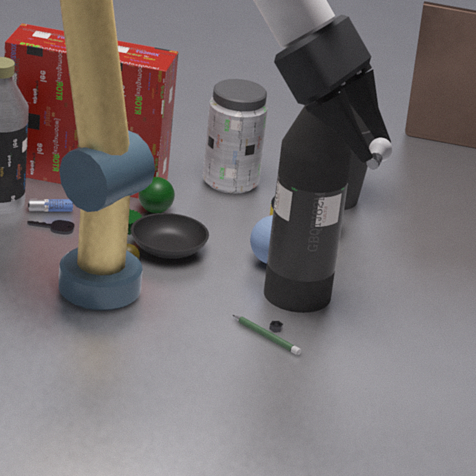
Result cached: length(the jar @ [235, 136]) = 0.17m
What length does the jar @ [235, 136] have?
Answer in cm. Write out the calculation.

Real size ≈ 17.0 cm (your figure)
Answer: 17.0 cm
